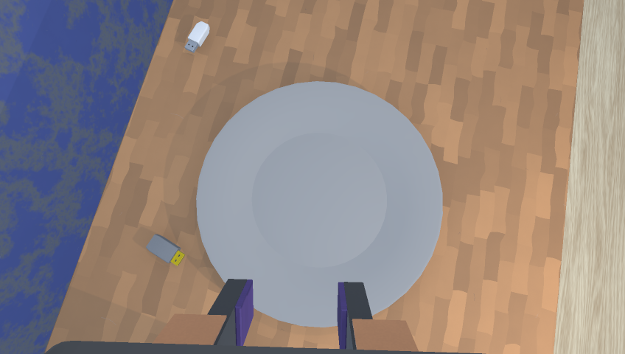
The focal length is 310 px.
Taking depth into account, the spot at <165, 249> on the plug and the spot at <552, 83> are 505 mm apart.
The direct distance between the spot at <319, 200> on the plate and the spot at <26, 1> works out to 555 mm.
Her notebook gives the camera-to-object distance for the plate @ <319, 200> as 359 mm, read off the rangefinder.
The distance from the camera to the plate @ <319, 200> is 359 mm.
